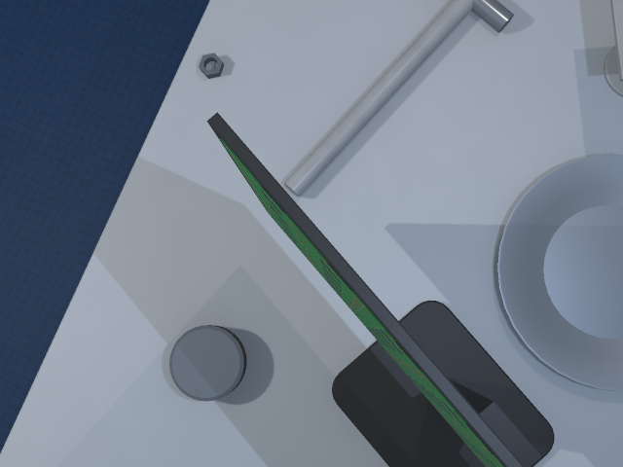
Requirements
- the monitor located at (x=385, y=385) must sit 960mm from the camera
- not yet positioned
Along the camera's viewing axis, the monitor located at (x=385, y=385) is 863mm out.
